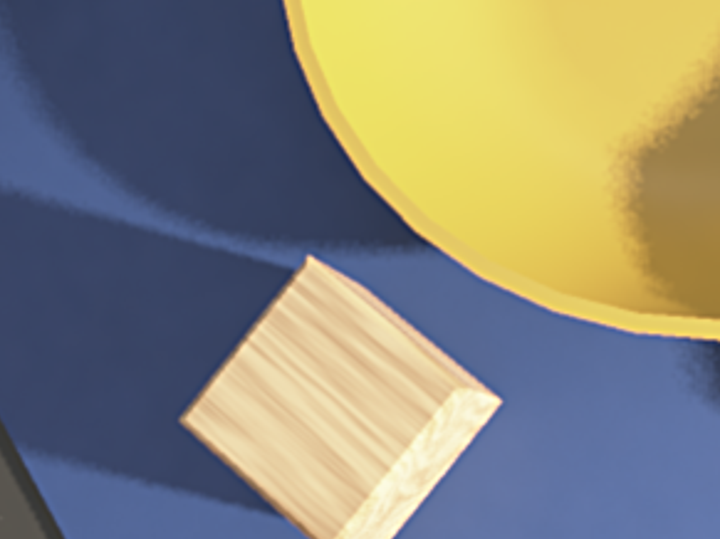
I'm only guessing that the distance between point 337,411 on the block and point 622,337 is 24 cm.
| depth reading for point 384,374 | 17.3 cm |
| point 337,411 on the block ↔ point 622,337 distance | 5.9 cm |
